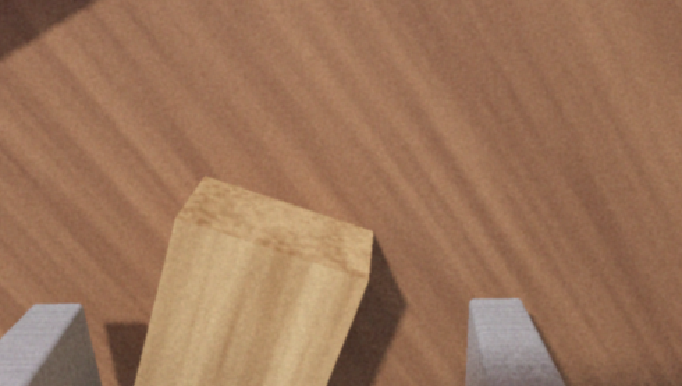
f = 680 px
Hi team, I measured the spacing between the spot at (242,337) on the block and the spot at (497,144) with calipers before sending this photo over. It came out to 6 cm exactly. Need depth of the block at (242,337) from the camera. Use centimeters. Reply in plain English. That's 13 cm.
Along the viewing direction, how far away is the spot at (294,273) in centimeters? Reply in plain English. The camera is 12 cm from the spot at (294,273).
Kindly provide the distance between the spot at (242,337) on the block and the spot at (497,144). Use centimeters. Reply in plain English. It comes to 6 cm.
